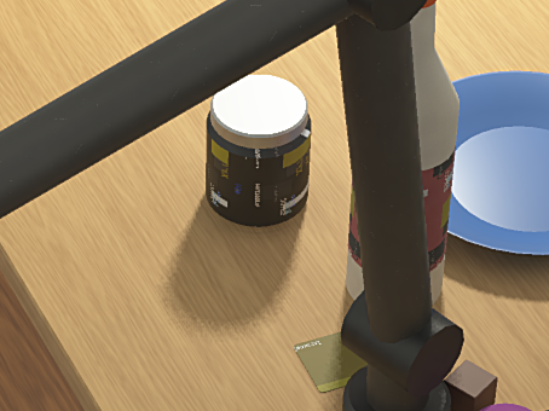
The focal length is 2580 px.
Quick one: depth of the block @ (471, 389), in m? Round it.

The depth of the block @ (471, 389) is 1.9 m.

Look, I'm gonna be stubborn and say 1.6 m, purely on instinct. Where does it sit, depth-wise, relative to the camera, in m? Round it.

The depth of the block @ (471, 389) is 1.9 m.

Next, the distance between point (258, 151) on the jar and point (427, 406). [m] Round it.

A string stretched from point (258, 151) on the jar to point (427, 406) would measure 0.3 m.

